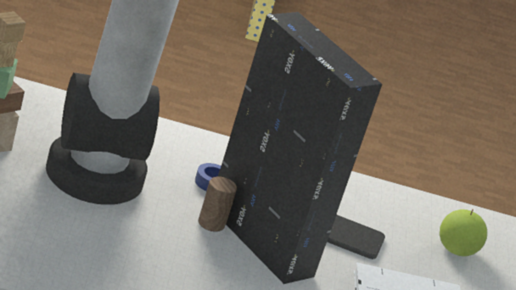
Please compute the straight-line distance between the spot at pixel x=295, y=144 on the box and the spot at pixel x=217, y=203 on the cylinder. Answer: ~0.16 metres
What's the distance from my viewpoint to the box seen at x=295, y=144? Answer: ~2.12 metres
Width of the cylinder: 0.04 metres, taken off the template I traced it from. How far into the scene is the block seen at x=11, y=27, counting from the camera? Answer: ~2.22 metres
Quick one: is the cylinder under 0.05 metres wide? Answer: yes
